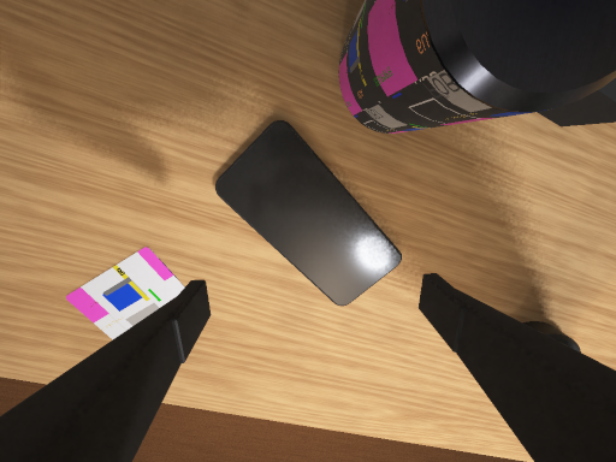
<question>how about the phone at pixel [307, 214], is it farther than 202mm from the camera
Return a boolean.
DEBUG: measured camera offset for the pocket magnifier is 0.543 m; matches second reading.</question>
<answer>false</answer>
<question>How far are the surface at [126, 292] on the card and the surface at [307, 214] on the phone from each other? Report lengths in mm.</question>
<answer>approximately 163mm</answer>
